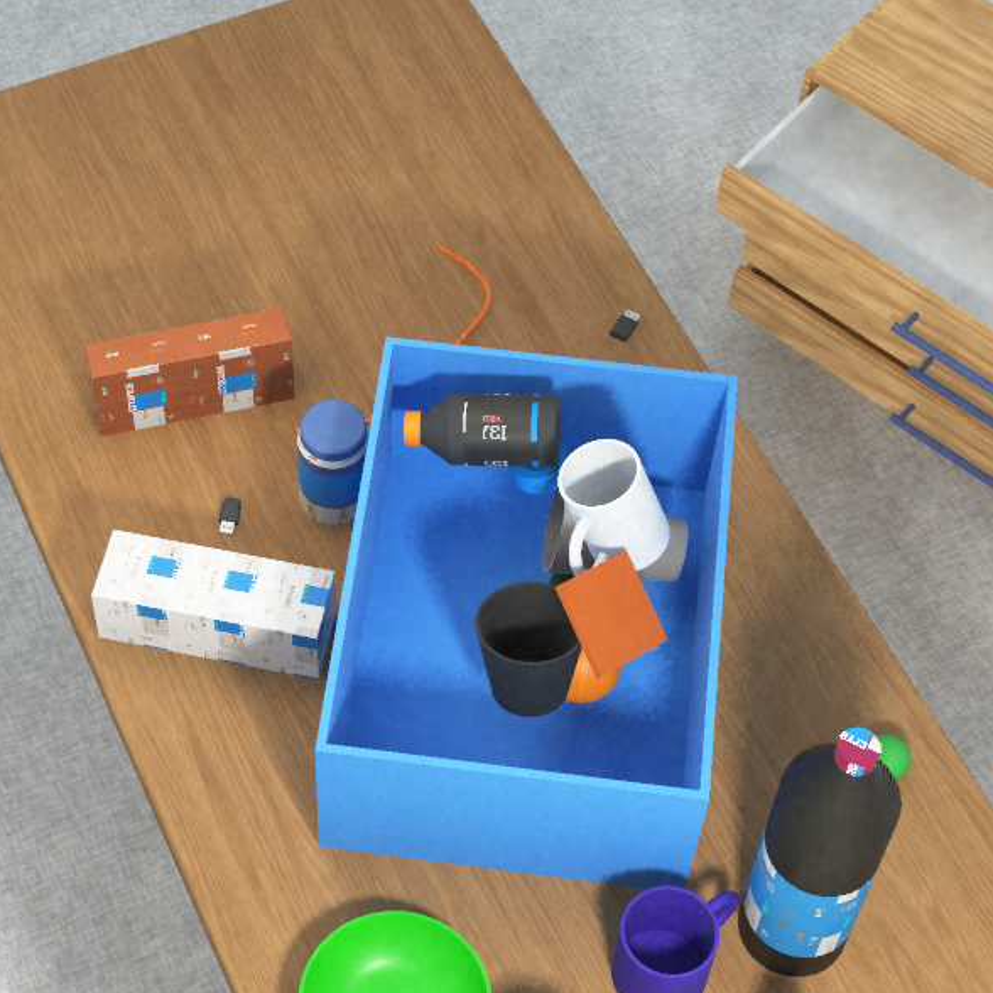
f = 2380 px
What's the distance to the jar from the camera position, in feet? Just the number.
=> 6.7
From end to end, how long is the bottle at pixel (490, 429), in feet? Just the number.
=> 0.4
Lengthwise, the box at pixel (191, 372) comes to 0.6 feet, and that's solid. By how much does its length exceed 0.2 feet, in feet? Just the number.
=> 0.4
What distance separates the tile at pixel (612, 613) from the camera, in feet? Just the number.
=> 6.3
